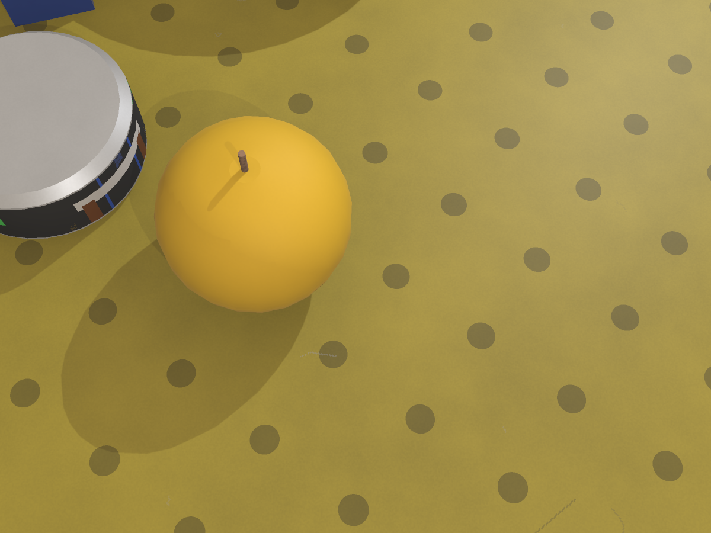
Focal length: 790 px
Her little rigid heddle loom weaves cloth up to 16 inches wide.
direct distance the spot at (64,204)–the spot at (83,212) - 0.5 inches
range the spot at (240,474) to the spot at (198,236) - 3.6 inches
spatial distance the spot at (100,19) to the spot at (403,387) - 8.9 inches
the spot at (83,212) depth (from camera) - 12.6 inches
